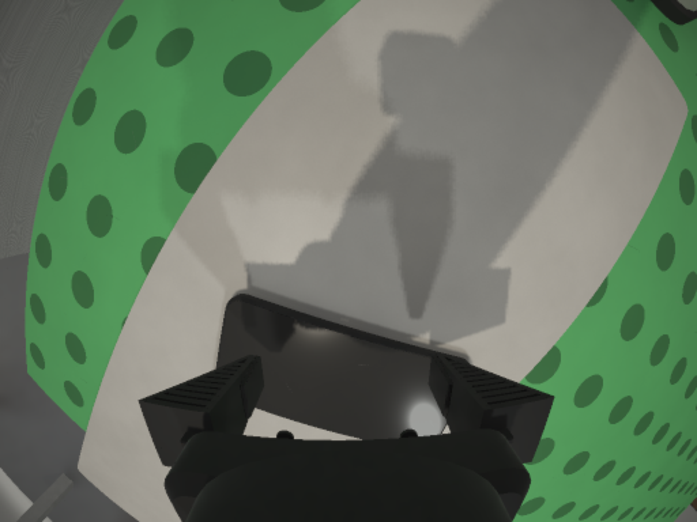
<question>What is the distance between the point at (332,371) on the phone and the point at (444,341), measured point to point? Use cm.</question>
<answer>6.3 centimeters</answer>
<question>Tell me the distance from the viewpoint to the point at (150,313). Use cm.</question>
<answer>17 centimeters</answer>
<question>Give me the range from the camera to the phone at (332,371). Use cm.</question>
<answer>16.1 centimeters</answer>
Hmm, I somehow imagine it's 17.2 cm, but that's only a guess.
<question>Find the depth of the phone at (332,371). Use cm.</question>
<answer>16.1 centimeters</answer>
